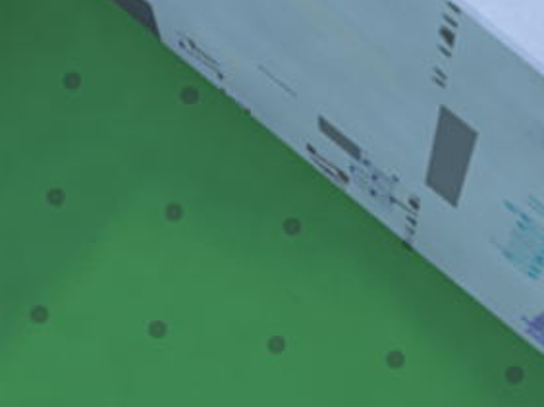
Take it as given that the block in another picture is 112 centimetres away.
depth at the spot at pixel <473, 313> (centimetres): 54
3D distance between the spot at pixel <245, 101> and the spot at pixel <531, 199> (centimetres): 13
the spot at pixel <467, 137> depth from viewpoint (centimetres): 40
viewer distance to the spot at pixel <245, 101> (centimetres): 53
